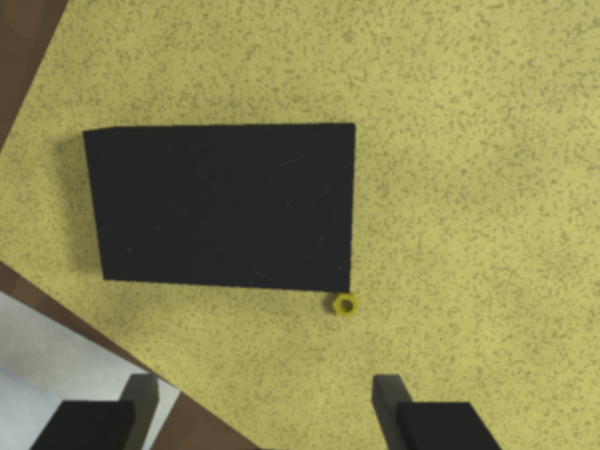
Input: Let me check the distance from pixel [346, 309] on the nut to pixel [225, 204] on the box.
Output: 9.7 centimetres
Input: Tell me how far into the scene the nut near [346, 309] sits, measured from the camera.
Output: 25.4 centimetres
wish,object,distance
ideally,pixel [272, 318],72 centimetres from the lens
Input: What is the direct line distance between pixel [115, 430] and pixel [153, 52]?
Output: 19.2 centimetres
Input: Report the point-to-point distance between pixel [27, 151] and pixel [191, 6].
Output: 13.1 centimetres
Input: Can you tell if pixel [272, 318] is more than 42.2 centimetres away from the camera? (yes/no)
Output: no
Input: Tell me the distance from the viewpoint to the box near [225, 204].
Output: 20.9 centimetres
